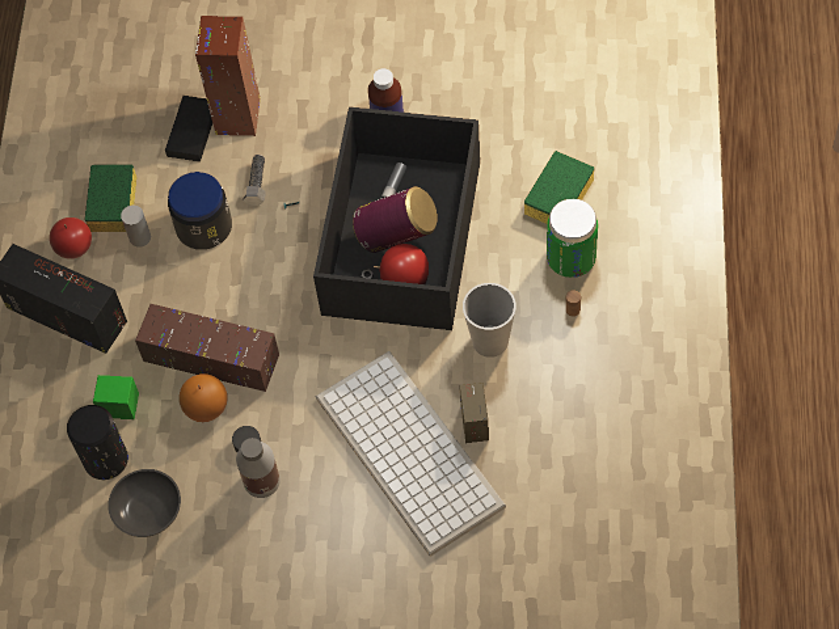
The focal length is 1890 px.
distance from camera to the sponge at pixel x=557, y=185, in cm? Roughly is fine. 290
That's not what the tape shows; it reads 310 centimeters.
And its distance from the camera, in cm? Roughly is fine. 310
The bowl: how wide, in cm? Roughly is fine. 11
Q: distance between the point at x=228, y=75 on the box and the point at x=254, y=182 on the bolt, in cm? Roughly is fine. 19
